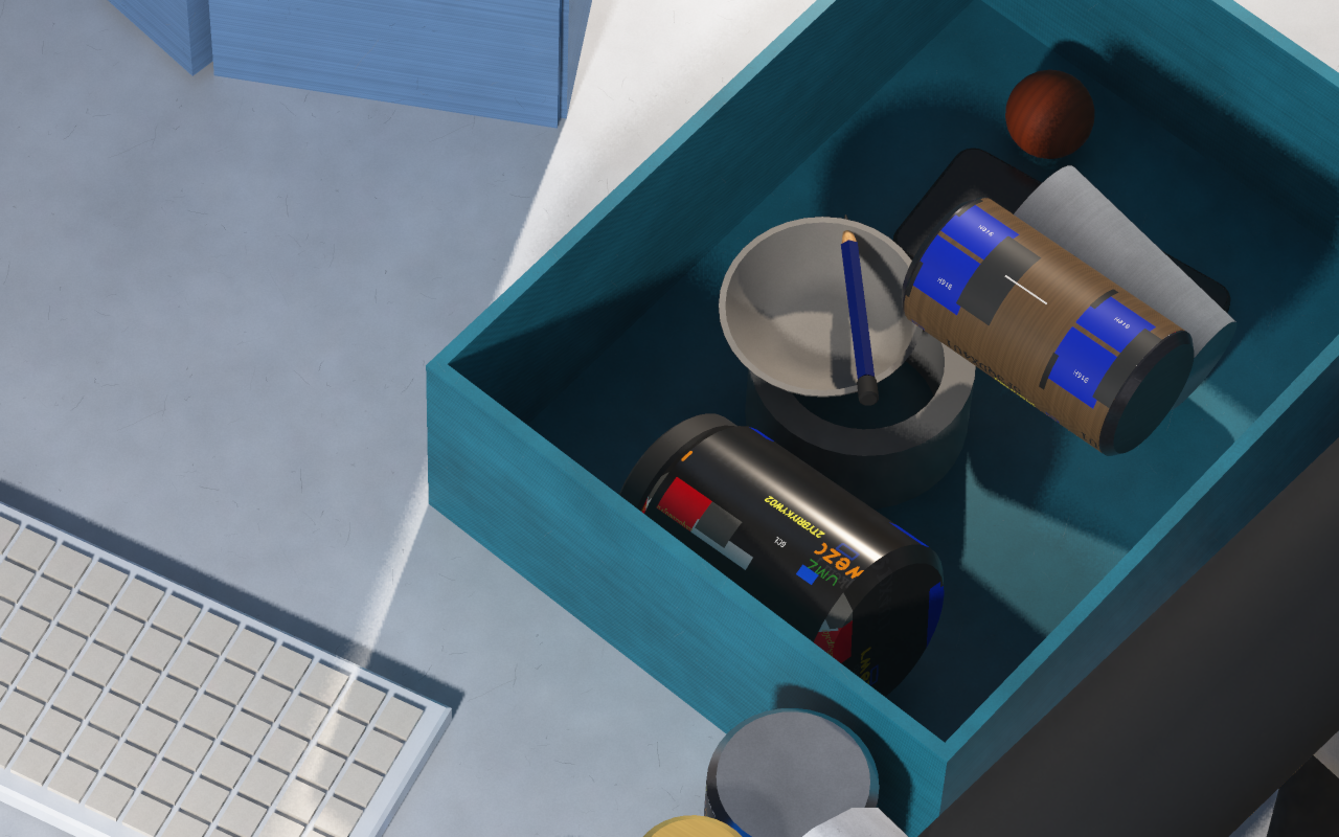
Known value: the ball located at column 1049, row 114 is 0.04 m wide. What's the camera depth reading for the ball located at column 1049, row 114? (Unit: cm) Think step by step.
Actual span = 4.0 cm (your figure)
Opposite edges: (1009, 100), (1091, 128)
Span in pixels = √((1091 - 1009)² + (128 - 100)²) = 87 px
Focal length ≈ 5510 px
Depth = focal length · actual span / span in pixels = 5510 · 4.0 / 87 = 253.3 cm
